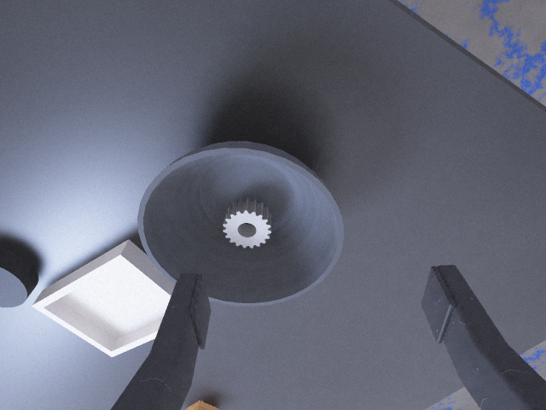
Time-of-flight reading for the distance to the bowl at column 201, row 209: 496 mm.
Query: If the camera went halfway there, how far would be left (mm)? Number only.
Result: 248
